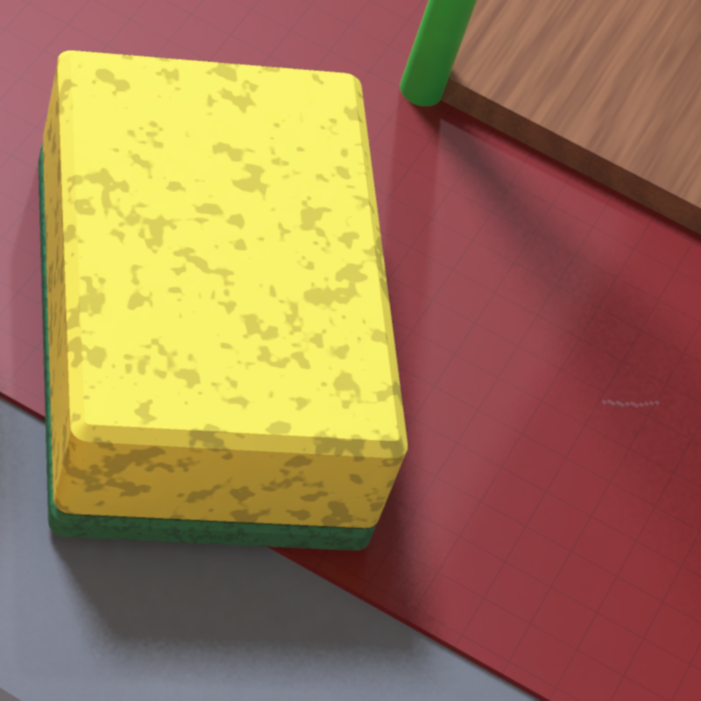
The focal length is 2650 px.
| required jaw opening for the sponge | 2.4 inches |
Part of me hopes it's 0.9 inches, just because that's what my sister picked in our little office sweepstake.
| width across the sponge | 2.4 inches |
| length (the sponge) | 3.5 inches |
